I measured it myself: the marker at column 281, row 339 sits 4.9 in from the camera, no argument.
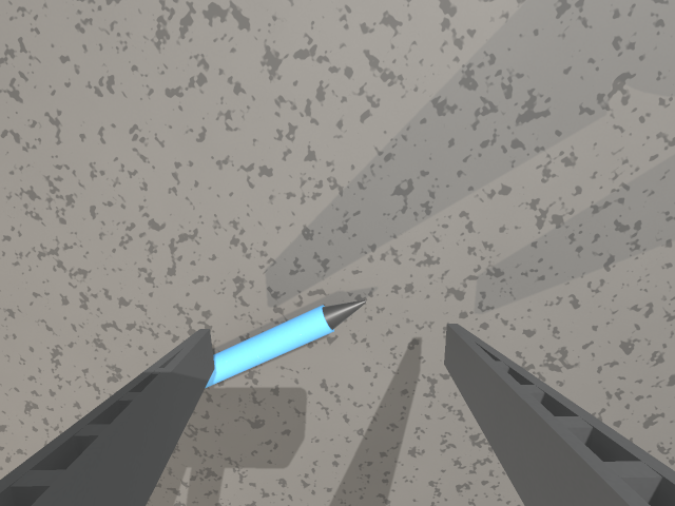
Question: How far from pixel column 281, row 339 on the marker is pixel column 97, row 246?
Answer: Straight line: 3.5 in.

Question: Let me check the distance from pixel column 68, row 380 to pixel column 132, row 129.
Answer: Straight line: 4.9 in.

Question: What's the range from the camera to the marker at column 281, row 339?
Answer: 4.9 in.

